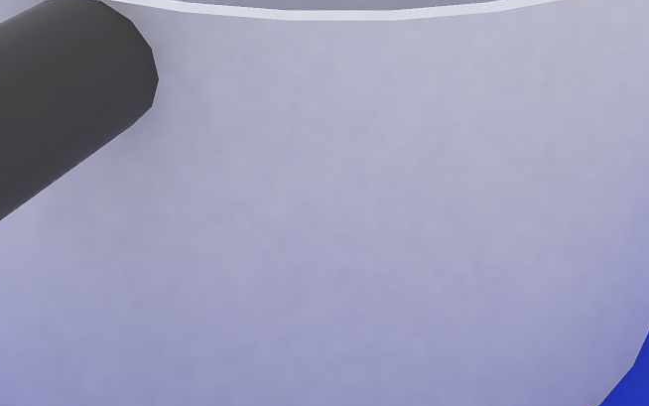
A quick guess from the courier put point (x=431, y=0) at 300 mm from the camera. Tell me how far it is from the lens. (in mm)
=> 381 mm.
